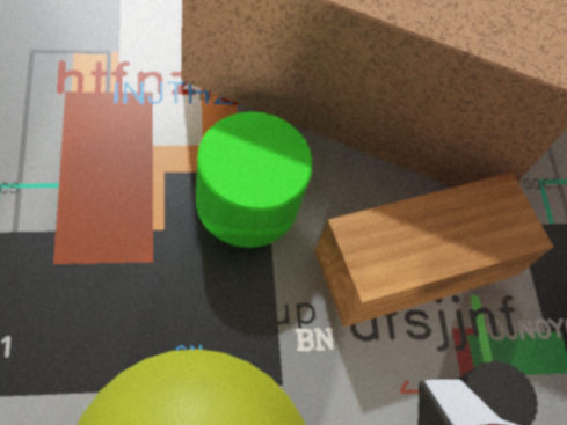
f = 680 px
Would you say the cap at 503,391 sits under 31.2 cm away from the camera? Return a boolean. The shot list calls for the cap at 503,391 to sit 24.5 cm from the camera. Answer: True
